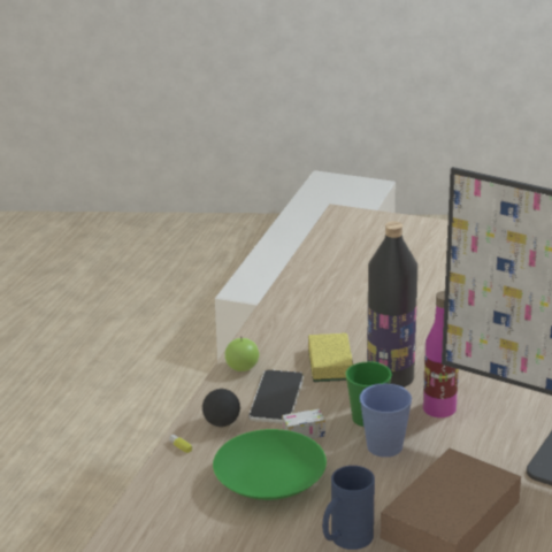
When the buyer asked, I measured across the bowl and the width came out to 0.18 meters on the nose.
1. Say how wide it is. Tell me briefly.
0.18 meters
